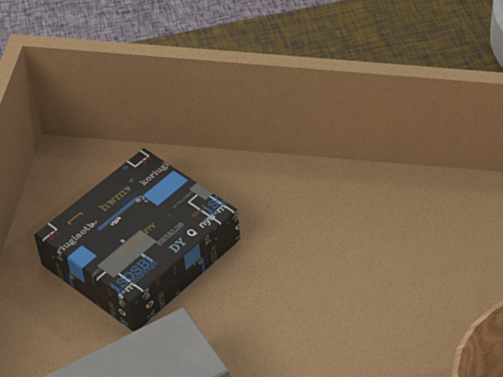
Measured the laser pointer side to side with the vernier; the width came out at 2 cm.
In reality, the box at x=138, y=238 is 9 cm wide.
